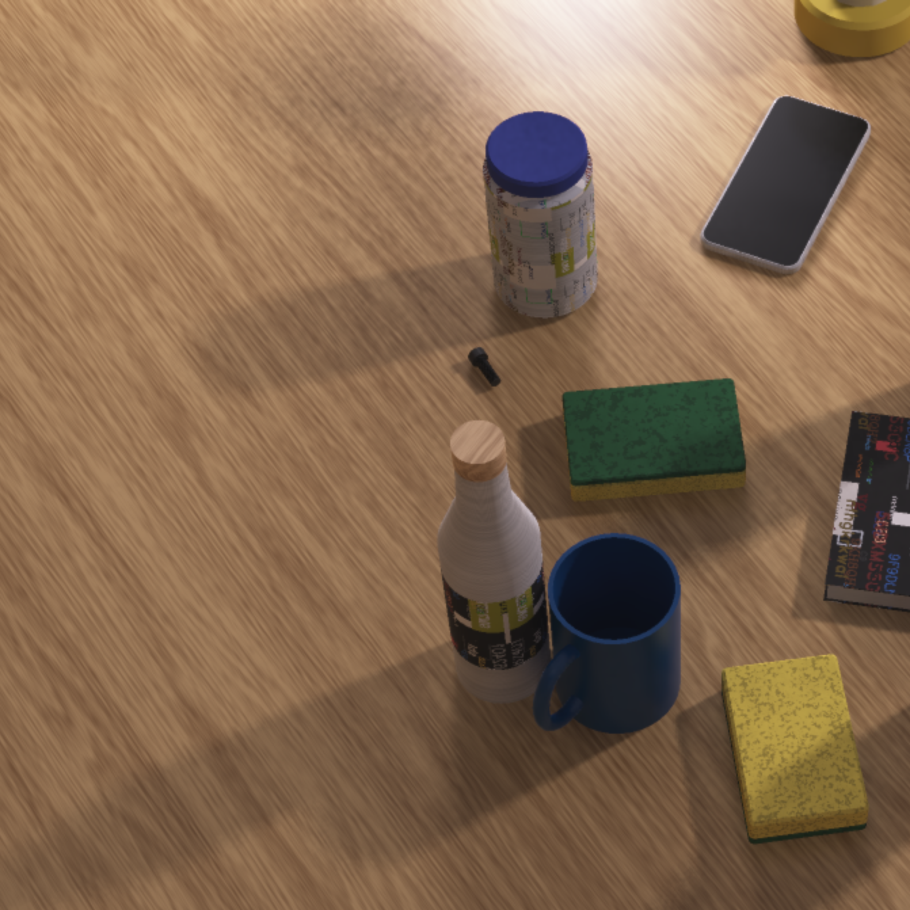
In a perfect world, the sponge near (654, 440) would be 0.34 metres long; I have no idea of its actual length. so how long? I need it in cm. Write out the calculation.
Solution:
Depth ≈ 160.8 cm
Endpoints: (567, 447), (740, 432)
Apparent size = √((740 - 567)² + (447 - 432)²) = 174 px
Focal length ≈ 2460 px
Physical size = depth · apparent size / focal length = 160.8 · 174 / 2460 = 11.4 cm
